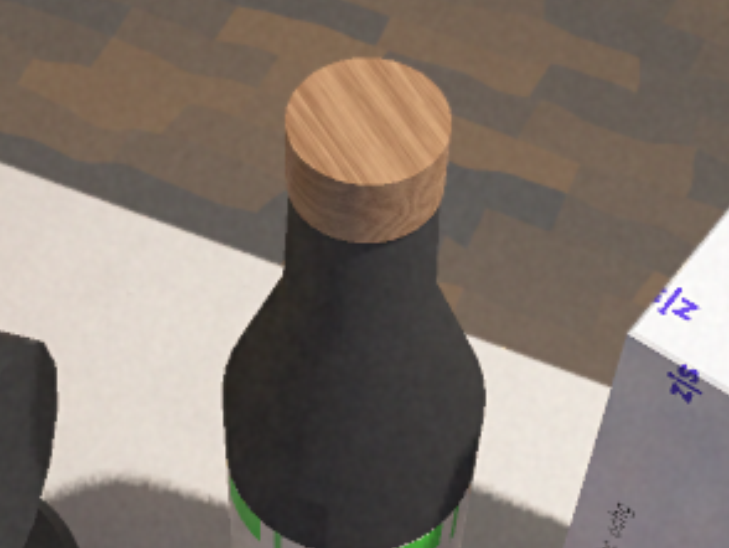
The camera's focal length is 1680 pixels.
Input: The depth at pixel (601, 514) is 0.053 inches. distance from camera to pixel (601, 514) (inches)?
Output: It looks closer to 14.6 inches, so I'd double-check that 0.053 inches.
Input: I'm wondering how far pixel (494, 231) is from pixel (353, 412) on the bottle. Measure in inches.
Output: Straight line: 50.3 inches.
